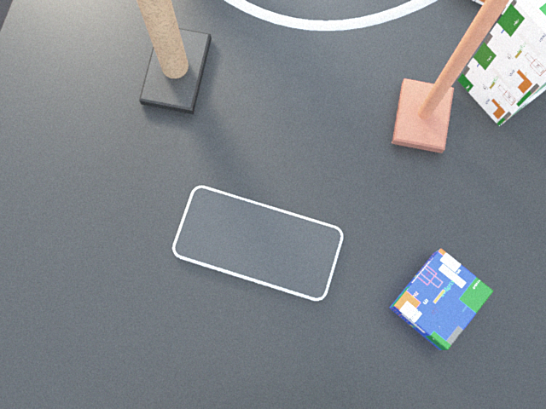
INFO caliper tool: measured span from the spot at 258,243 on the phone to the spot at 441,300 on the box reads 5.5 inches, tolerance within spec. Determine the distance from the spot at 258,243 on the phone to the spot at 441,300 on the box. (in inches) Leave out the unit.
5.5

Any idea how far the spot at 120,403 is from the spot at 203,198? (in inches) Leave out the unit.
6.4

